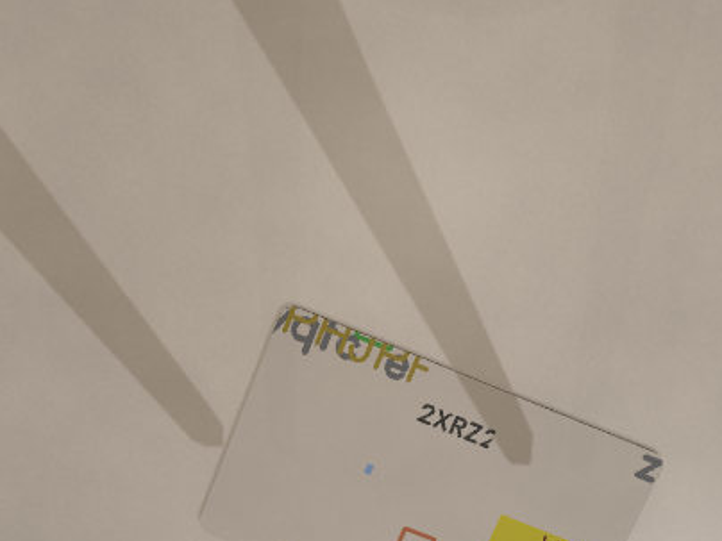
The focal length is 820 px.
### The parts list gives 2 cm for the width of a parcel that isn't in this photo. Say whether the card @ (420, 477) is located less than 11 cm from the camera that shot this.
nope

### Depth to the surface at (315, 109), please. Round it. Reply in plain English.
16 cm.

